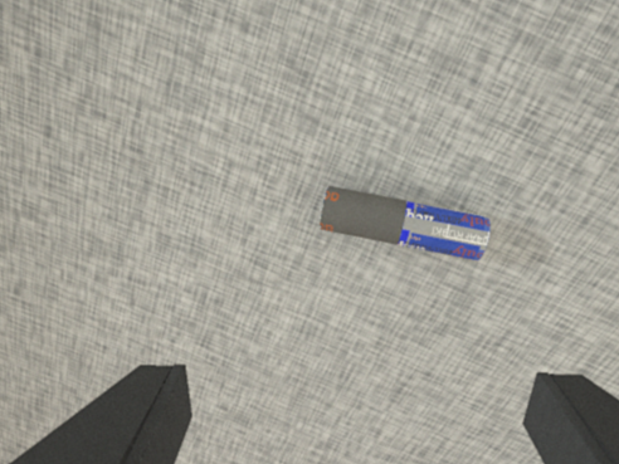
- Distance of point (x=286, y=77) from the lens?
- 173mm.
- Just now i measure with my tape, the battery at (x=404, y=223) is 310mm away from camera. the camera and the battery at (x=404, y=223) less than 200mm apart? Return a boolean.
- False
